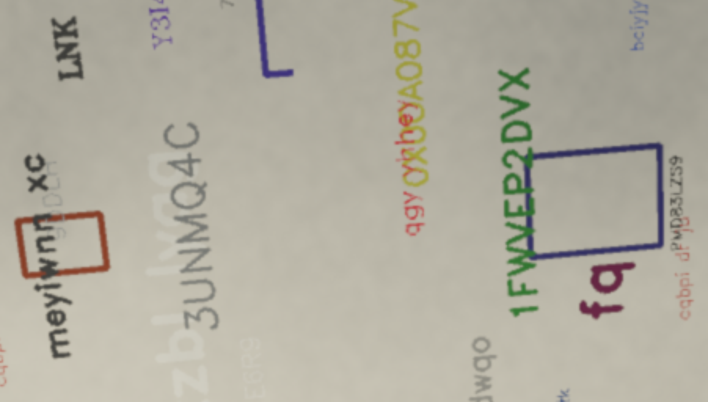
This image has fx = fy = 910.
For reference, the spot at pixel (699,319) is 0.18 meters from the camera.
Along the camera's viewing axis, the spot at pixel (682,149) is 0.17 meters out.
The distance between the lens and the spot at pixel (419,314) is 0.17 meters.
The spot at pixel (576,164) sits 0.17 meters from the camera.
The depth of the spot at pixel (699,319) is 0.18 meters.
